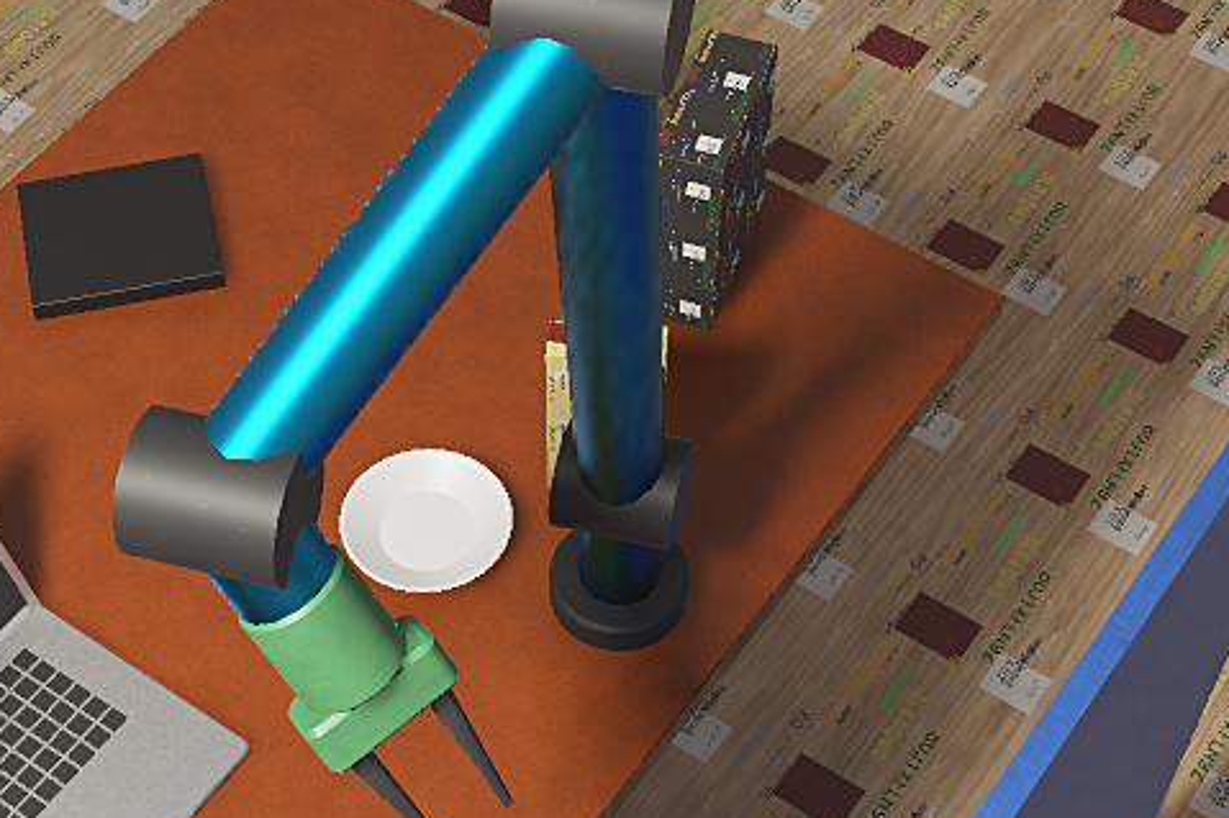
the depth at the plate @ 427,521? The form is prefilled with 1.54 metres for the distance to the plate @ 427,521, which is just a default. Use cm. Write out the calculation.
Actual span ≈ 14.3 cm
Edge pixels: (339, 520), (511, 520)
Span in the image = 511 - 339 = 172 px
Focal length ≈ 2320 px
Depth = focal length · actual span / span in the image = 2320 · 14.3 / 172 = 192.9 cm
